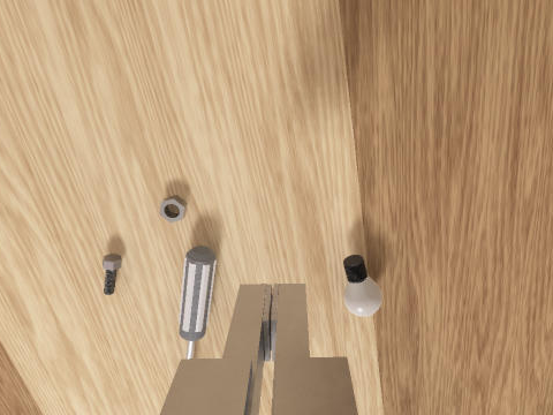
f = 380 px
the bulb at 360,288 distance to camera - 21 cm
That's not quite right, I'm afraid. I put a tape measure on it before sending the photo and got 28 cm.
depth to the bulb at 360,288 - 28 cm
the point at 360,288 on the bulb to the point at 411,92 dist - 15 cm
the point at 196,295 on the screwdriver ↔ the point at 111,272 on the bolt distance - 7 cm
